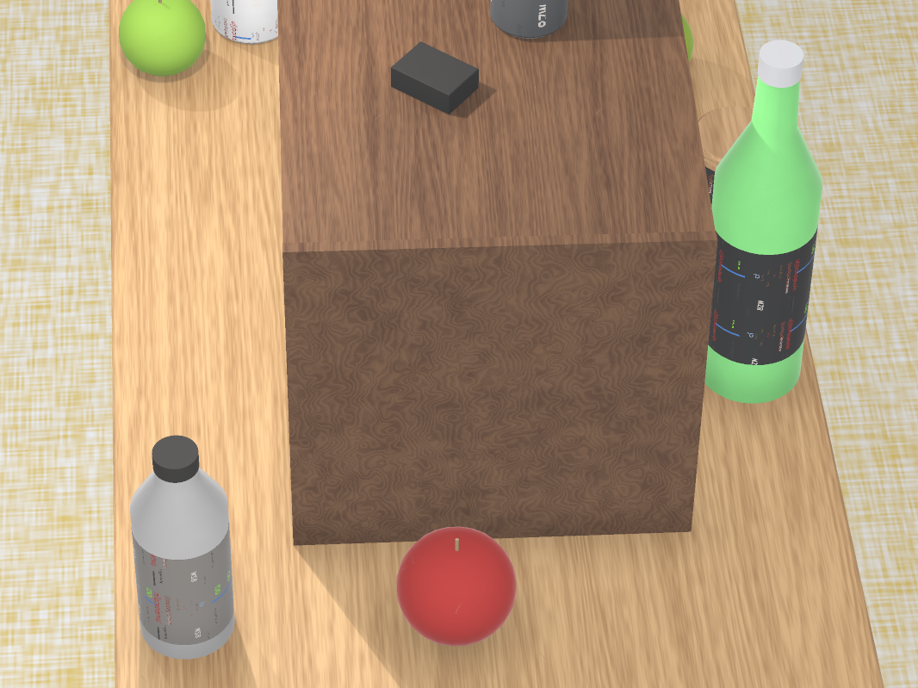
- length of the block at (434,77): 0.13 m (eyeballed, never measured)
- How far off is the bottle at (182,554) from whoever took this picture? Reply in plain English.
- The depth of the bottle at (182,554) is 2.16 m.
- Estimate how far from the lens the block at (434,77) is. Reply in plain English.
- The z-distance from the camera to the block at (434,77) is 2.21 m.
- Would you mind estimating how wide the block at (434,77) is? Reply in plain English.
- The block at (434,77) has a width of 0.04 m.
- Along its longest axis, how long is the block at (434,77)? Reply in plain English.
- The span of the block at (434,77) along its longest direction is 0.05 m.
